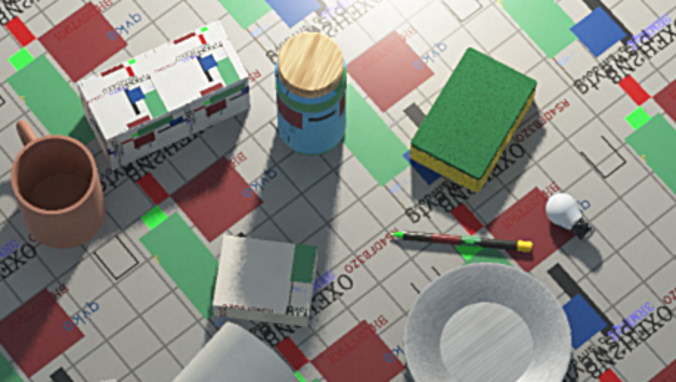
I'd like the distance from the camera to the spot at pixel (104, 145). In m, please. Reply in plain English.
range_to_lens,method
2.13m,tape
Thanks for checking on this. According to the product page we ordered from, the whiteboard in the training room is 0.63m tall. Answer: The depth of the spot at pixel (104, 145) is 2.13m.
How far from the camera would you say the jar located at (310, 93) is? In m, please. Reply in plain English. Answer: The z-distance from the camera to the jar located at (310, 93) is 2.03m.
